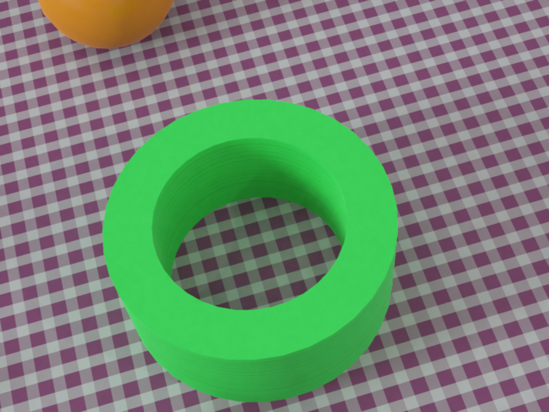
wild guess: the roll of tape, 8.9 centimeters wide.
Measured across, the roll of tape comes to 11.3 centimeters.
